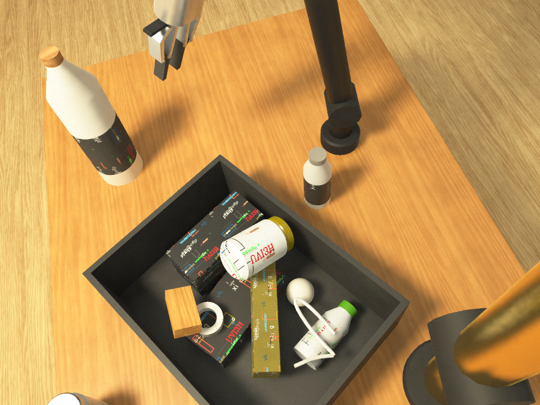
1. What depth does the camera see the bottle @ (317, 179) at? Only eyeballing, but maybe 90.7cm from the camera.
79.9cm
